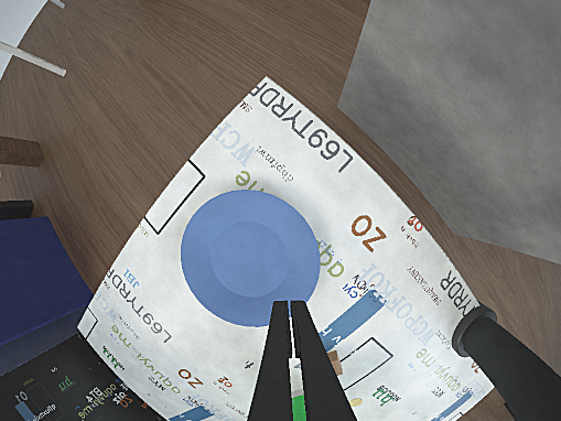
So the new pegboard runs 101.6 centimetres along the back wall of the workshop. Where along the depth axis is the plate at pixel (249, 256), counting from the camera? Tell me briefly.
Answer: Maybe 29.3 centimetres.
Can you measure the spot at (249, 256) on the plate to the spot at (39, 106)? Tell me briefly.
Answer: Looks like 236.5 centimetres.
